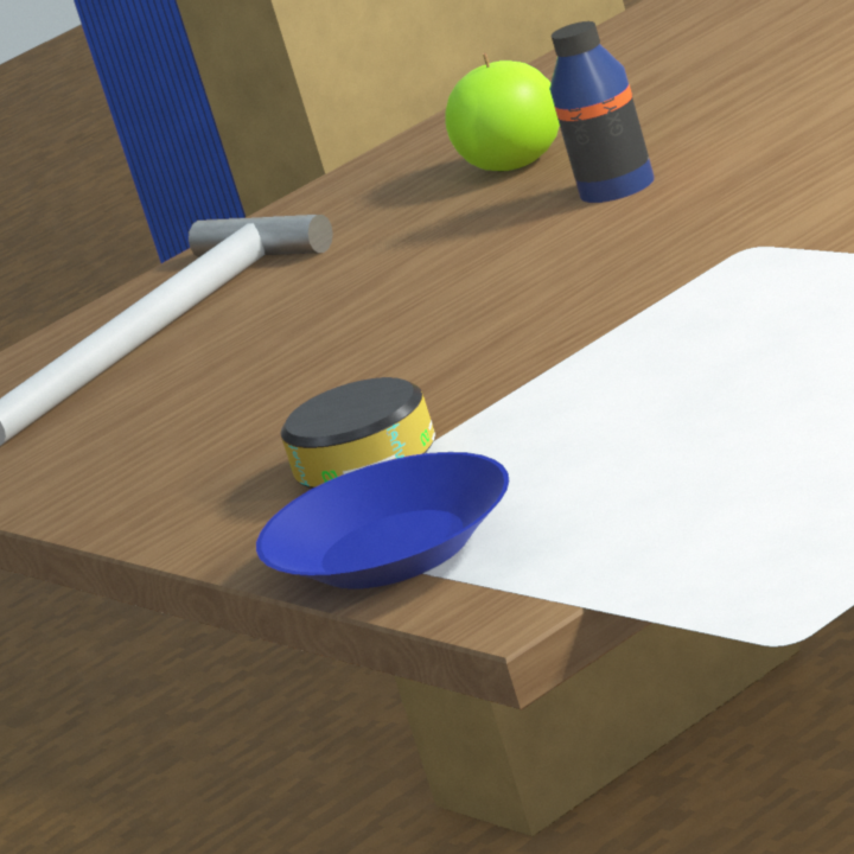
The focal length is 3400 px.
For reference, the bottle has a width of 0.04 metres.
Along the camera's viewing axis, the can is 1.56 metres out.
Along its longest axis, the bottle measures 0.1 metres.
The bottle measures 0.04 metres across.
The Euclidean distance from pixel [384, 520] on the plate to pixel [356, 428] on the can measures 0.06 metres.
